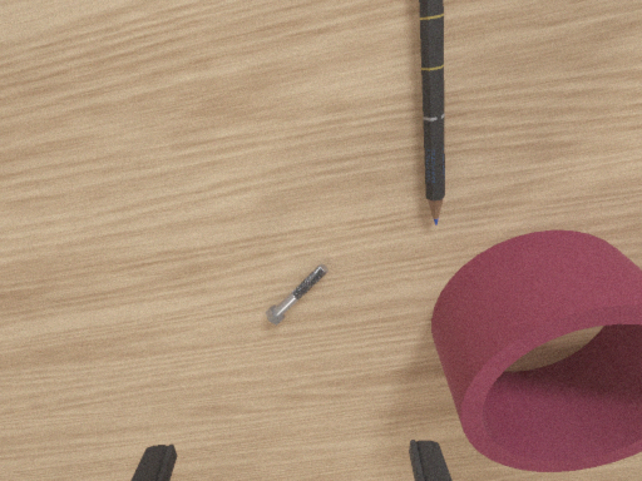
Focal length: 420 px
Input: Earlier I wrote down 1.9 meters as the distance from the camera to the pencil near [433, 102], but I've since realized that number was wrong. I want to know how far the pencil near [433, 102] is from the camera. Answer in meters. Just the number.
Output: 0.139
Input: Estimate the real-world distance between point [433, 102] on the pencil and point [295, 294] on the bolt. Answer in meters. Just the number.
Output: 0.095
